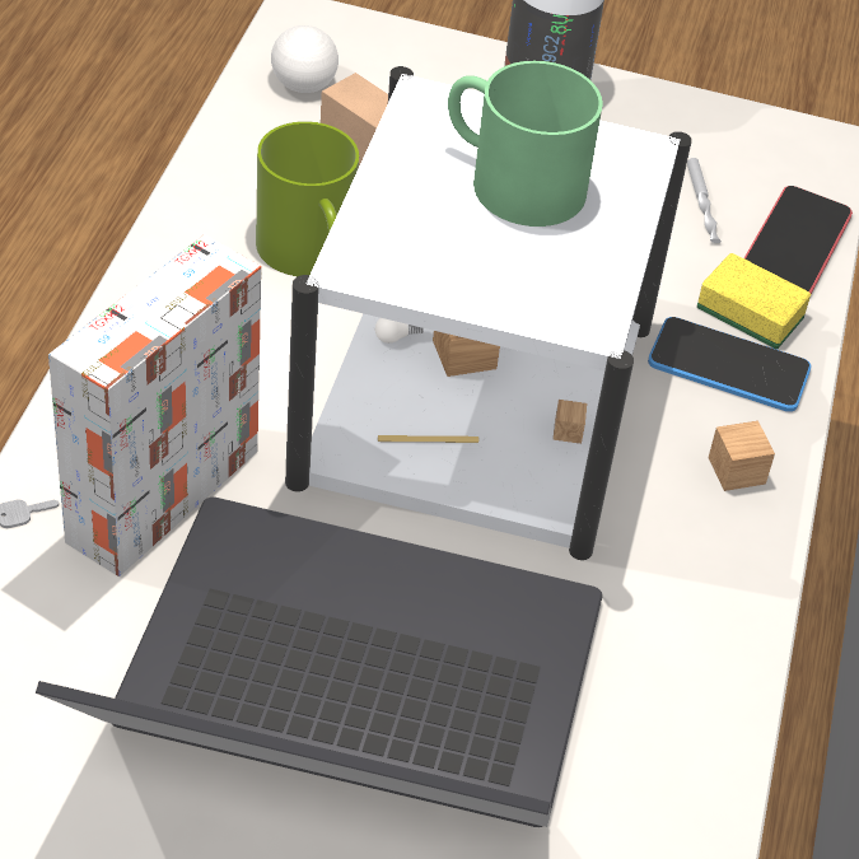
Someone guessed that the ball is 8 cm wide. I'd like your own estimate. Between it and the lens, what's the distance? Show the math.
True size ≈ 6.5 cm
Edges: (271, 59), (337, 59)
Size in the image = 337 − 271 = 66 px
Focal length ≈ 1960 px
Distance from the camera = focal length × true size ÷ size in the image = 1960 × 6.5 ÷ 66 = 193.0 cm
